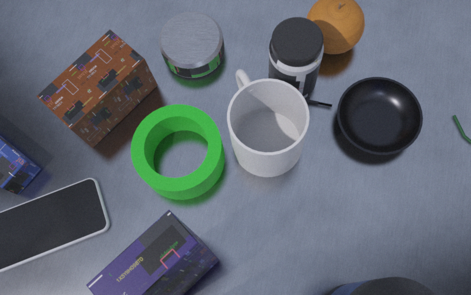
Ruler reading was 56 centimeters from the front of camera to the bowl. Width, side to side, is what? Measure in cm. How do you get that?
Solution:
Distance from the camera ≈ 56.0 cm, as given
Endpoints: (337, 115), (422, 115)
Span in the image = 422 - 337 = 85 px
Focal length ≈ 450 px
Actual span = distance from the camera * span in the image / focal length = 56.0 * 85 / 450 = 10.6 cm
